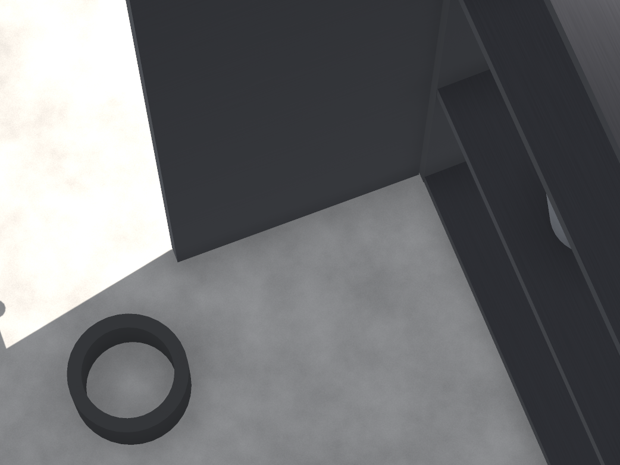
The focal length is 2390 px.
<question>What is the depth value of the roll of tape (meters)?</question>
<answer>Around 1.97 m.</answer>
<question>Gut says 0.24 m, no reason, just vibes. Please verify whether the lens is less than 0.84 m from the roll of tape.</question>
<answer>no</answer>
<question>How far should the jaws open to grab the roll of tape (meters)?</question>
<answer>That'd be about 0.1 m.</answer>
